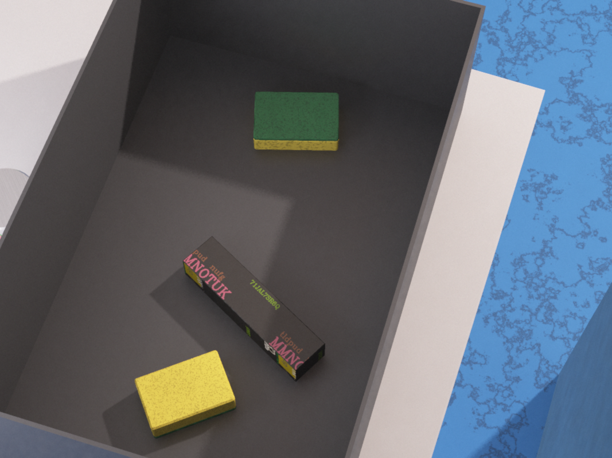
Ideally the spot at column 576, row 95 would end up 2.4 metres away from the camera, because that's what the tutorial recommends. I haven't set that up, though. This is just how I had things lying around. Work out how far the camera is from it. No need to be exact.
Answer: 2.7 metres
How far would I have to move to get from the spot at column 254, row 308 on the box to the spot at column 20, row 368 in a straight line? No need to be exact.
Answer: 0.3 metres
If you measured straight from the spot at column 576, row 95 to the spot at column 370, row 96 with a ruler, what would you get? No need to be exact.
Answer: 1.2 metres
